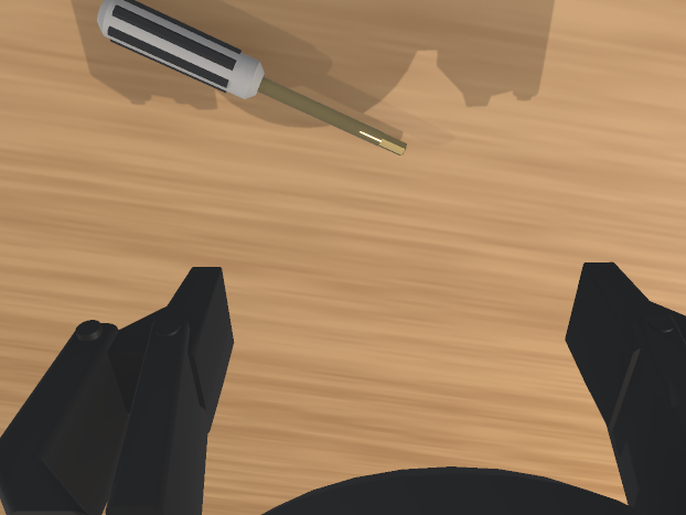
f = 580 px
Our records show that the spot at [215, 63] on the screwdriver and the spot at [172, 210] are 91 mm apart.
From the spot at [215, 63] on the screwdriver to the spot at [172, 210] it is 91 mm.
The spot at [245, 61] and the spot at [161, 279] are 142 mm apart.
